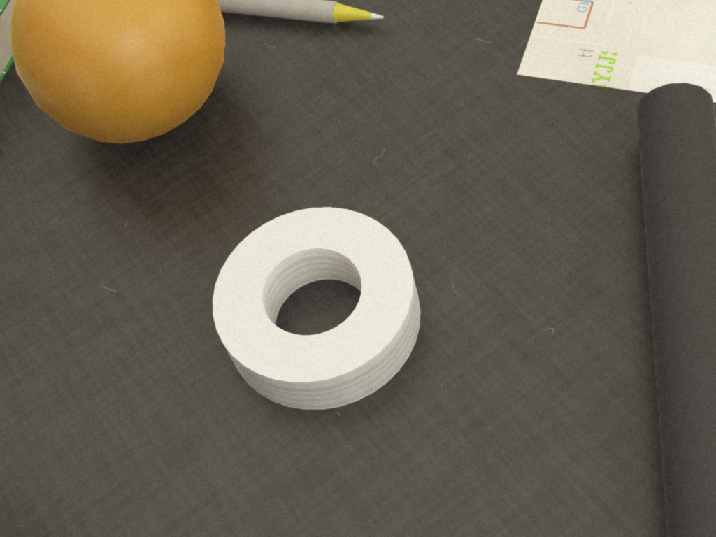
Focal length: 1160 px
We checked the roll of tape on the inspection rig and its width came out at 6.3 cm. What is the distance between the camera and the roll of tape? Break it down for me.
Physical span = 6.3 cm, as given
Edges: (228, 353), (409, 262)
Span in pixels = √((409 - 228)² + (353 - 262)²) = 203 px
Depth = focal length · physical span / span in pixels = 1160 · 6.3 / 203 = 36.0 cm
